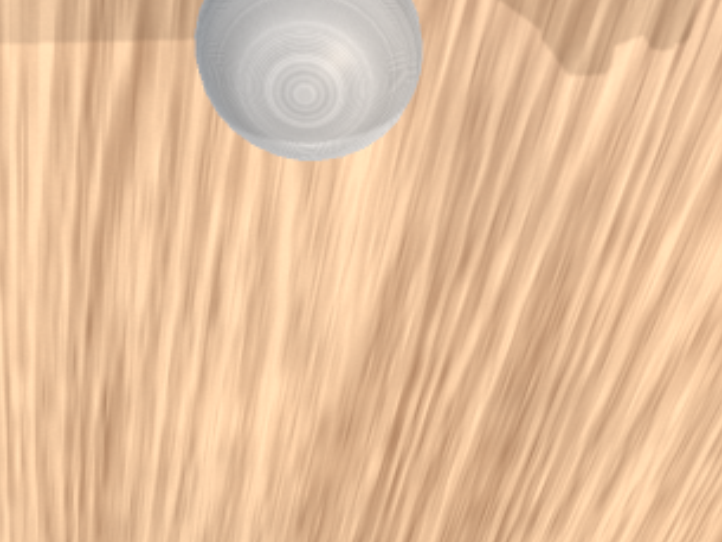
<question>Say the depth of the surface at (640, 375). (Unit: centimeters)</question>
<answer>Approximately 23.8 cm.</answer>
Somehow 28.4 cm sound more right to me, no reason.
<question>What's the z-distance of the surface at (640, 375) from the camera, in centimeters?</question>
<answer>Approximately 23.8 cm.</answer>
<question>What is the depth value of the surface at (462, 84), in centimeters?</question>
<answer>Approximately 19.3 cm.</answer>
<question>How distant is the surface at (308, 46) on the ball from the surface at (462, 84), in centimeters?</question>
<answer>Approximately 5.3 cm.</answer>
